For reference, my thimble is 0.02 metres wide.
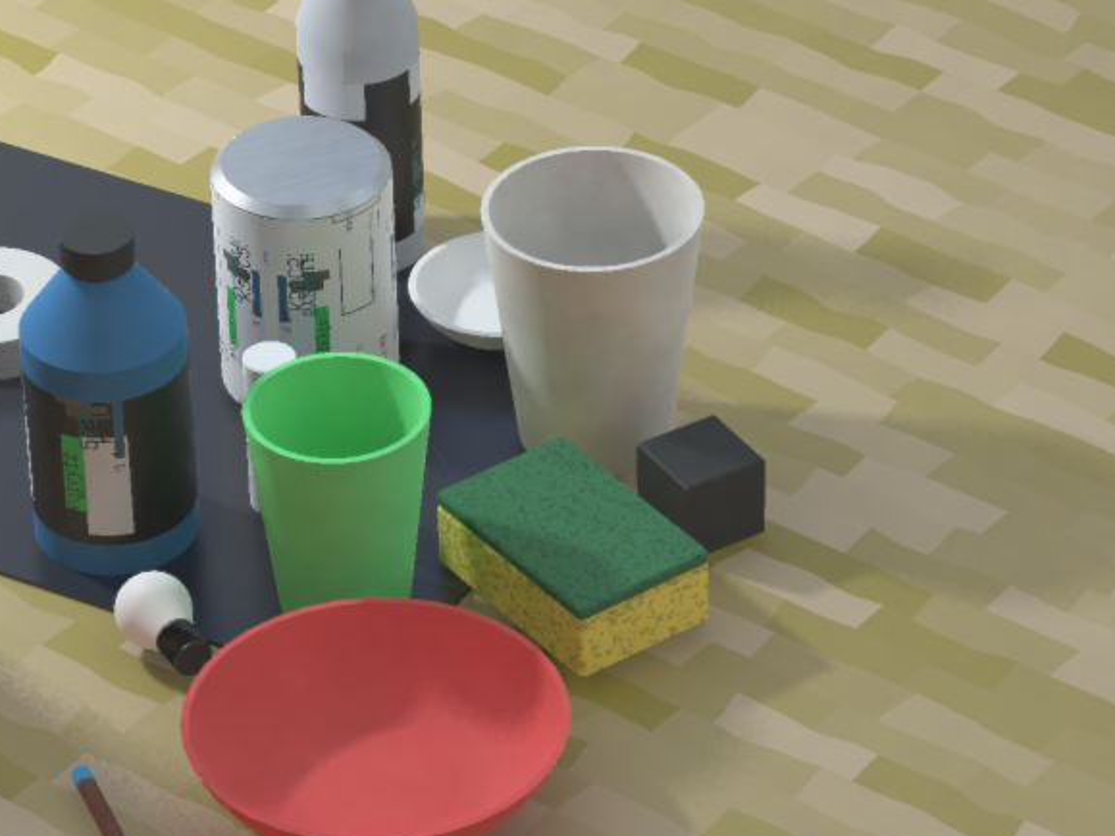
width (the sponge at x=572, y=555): 0.07 metres
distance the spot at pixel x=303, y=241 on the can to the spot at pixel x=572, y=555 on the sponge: 0.18 metres
